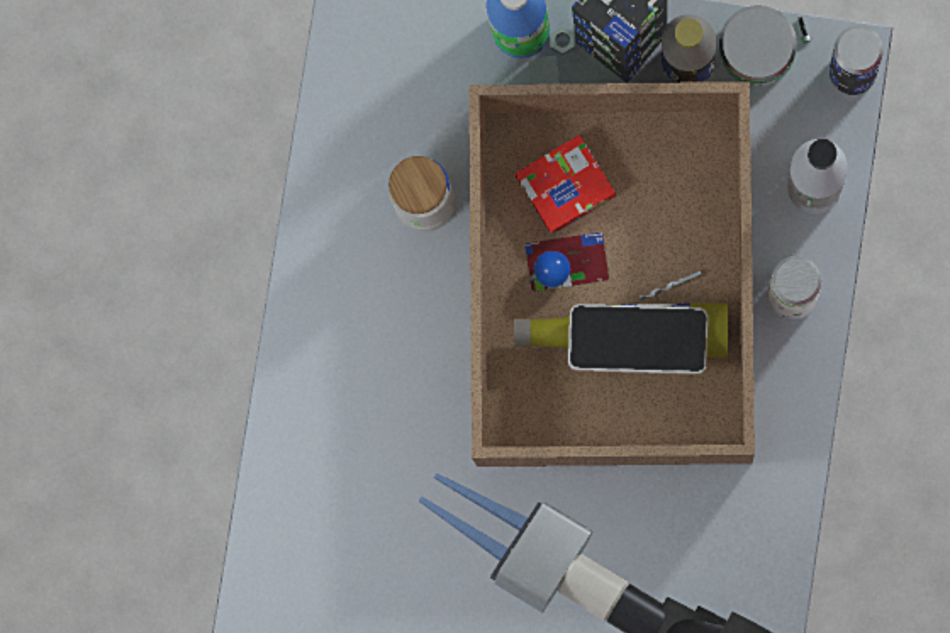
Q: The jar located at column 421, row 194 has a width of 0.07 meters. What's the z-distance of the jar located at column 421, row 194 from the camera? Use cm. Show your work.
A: Physical span ≈ 7.0 cm (given)
Opposite edges: (394, 207), (448, 180)
Apparent span = √((448 - 394)² + (207 - 180)²) = 60 px
Focal length ≈ 3870 px
Distance = focal length × physical span / apparent span = 3870 × 7.0 / 60 = 451.5 cm
